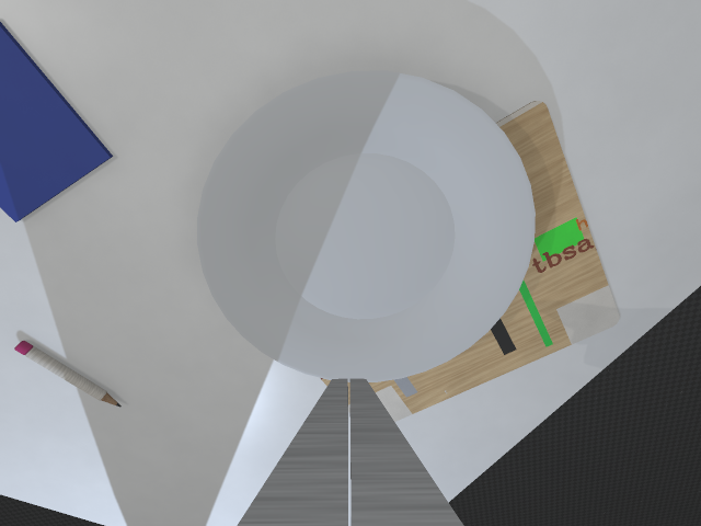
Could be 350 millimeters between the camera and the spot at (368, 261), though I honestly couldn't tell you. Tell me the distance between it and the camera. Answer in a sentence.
Measured from the camera, the spot at (368, 261) is 294 millimeters away.

